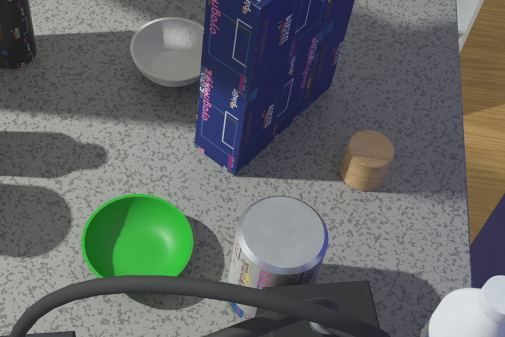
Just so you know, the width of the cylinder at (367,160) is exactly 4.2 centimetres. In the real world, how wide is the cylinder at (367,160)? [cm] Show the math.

True size ≈ 4.2 cm (given)
Answer: 4.2 cm
